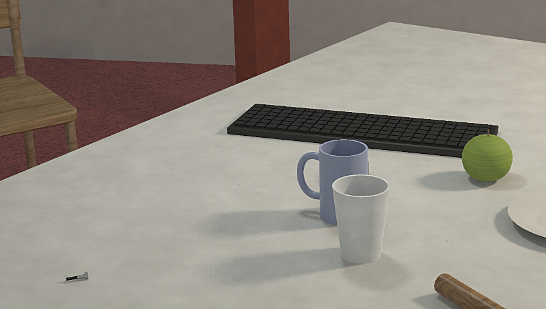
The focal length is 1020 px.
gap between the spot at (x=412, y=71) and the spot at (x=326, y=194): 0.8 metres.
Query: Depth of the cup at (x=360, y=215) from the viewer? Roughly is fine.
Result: Roughly 1.4 metres.
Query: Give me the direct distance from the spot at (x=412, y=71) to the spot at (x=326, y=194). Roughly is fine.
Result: 0.8 metres.
